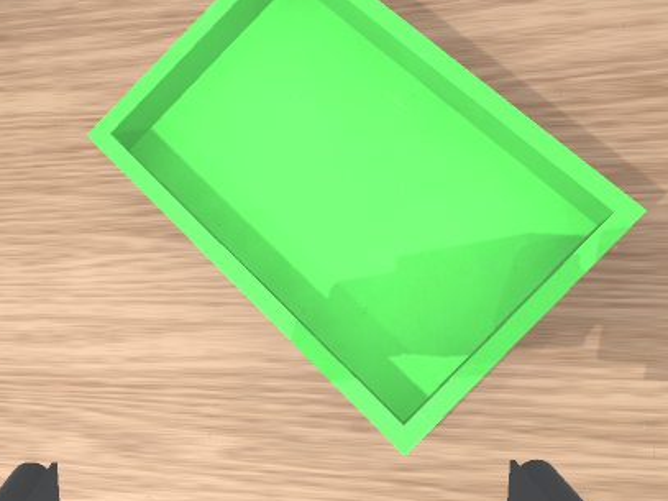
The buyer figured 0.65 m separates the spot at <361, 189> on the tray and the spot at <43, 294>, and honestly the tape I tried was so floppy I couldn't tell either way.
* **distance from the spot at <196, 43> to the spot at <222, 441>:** 0.152 m
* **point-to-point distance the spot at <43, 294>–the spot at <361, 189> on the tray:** 0.137 m
